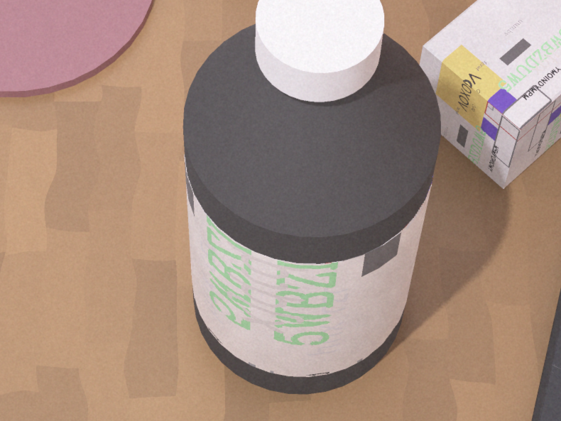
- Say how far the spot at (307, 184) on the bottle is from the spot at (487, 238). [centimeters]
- 14.5 centimetres
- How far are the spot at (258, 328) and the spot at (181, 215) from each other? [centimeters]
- 7.8 centimetres
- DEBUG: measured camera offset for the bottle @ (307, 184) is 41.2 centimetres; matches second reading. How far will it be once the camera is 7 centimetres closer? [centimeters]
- 34.2 centimetres
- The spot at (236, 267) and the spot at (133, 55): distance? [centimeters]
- 14.5 centimetres
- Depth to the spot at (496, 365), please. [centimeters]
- 52.3 centimetres
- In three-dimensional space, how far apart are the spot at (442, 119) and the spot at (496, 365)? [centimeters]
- 8.4 centimetres
